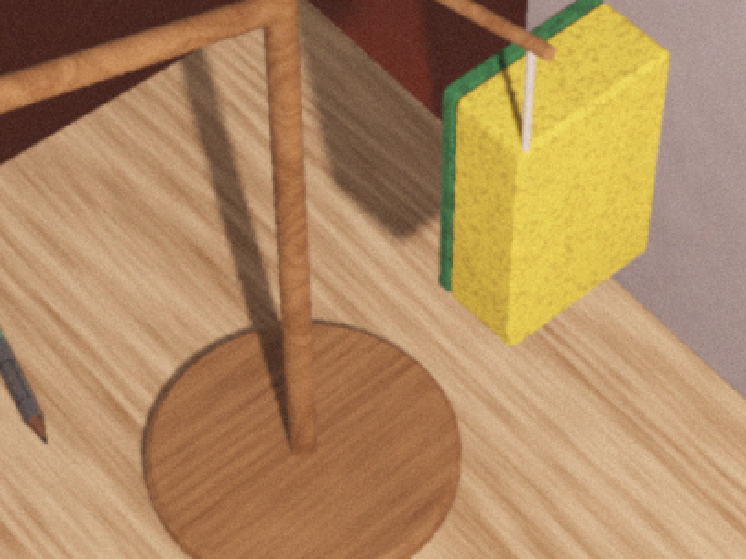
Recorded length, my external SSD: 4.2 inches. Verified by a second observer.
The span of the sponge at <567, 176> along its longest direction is 4.7 inches.
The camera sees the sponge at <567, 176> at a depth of 35.2 inches.
